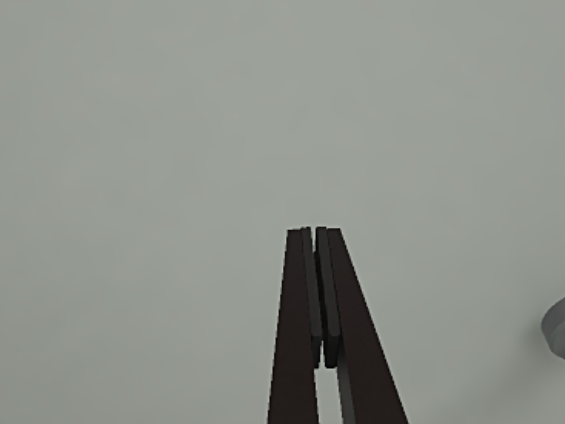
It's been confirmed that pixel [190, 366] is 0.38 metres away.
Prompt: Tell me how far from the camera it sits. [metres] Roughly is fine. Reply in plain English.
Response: It's 0.38 metres away.

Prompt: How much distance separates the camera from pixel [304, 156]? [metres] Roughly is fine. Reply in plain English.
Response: 0.26 metres.

